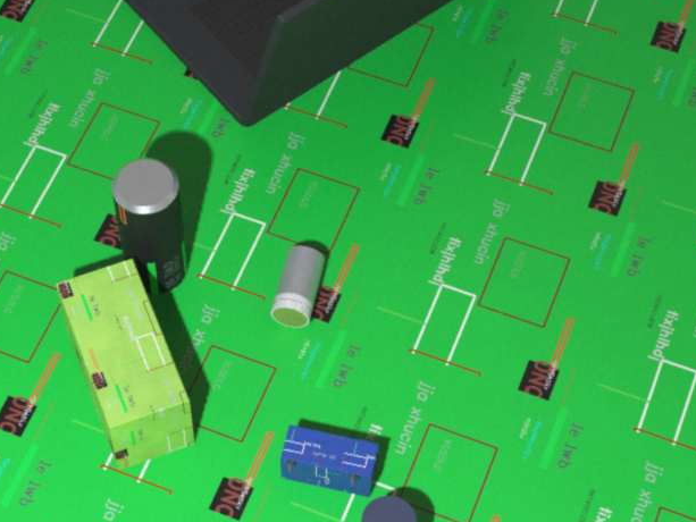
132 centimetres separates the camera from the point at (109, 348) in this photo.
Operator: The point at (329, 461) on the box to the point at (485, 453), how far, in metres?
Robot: Approximately 0.13 m.
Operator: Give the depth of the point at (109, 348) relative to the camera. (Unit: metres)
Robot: 1.32 m.
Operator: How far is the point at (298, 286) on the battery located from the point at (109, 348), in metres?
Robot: Approximately 0.18 m.
